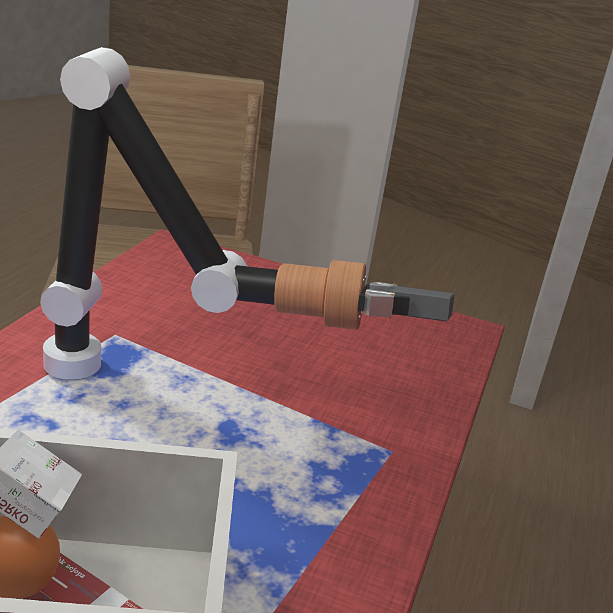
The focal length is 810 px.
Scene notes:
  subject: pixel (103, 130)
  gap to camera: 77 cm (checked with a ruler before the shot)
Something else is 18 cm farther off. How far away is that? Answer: 95 cm
